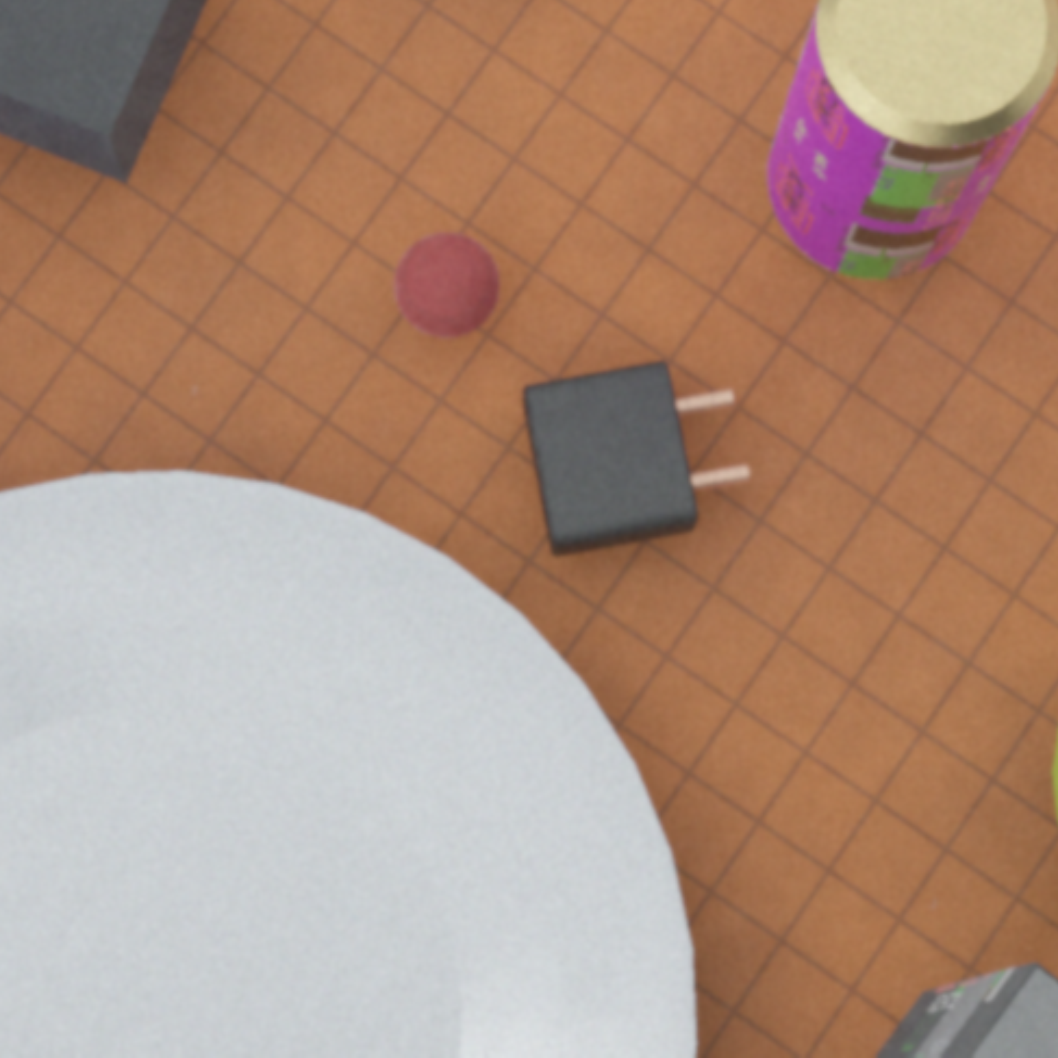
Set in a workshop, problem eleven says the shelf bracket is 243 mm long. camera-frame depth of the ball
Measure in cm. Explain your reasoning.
Physical size ≈ 2.5 cm
Edge pixels: (394, 285), (498, 285)
Apparent size = 498 − 394 = 104 px
Focal length ≈ 3590 px
Distance = focal length × physical size ÷ apparent size = 3590 × 2.5 ÷ 104 = 86.3 cm
